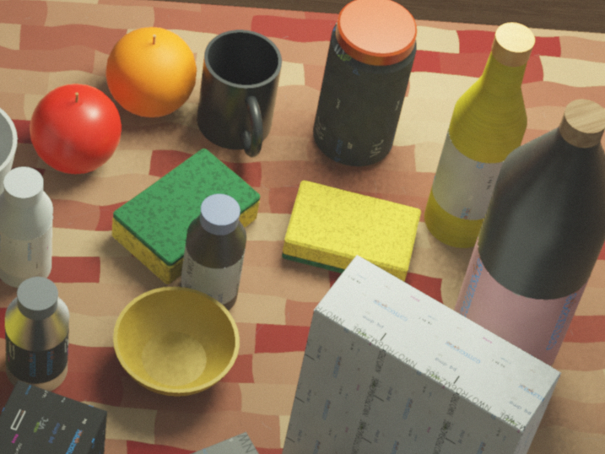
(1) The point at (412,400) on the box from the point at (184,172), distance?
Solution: Approx. 0.36 m
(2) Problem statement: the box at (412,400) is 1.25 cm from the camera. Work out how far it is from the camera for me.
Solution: That 1.25 cm doesn't fit this picture. I'd estimate 1.25 m.
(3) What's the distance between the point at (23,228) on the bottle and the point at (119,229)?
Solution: Approx. 0.11 m
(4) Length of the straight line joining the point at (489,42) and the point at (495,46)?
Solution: Approx. 0.32 m
